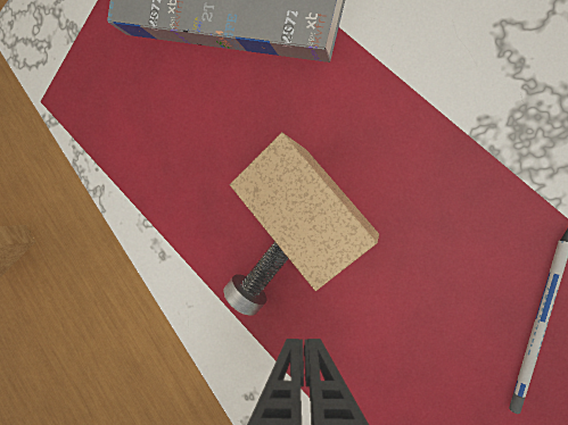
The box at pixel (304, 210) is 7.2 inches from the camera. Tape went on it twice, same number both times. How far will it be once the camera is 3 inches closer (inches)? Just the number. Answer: 4.2
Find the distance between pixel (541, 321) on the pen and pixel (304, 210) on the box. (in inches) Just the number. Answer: 6.3
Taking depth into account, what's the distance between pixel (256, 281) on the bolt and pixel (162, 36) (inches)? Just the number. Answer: 8.2
